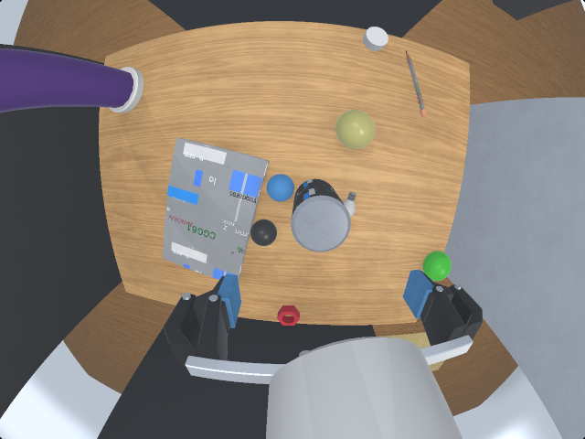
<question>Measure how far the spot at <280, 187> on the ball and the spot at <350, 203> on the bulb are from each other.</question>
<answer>about 0.109 meters</answer>
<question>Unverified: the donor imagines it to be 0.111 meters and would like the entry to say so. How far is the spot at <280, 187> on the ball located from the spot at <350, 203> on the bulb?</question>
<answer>about 0.109 meters</answer>
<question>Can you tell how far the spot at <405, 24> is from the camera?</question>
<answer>about 0.436 meters</answer>
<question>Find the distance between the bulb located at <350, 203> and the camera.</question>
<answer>about 0.336 meters</answer>
